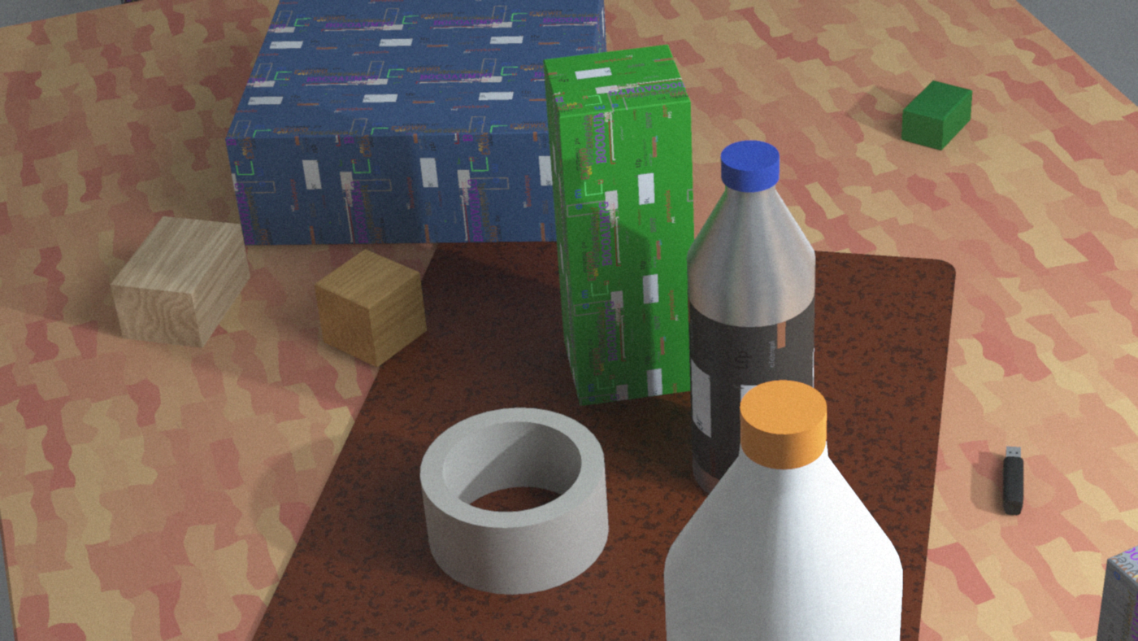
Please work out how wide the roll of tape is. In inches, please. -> about 3.8 inches
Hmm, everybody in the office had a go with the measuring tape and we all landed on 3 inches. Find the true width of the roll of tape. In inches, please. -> 3 inches
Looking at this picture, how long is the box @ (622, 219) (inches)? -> about 6.5 inches
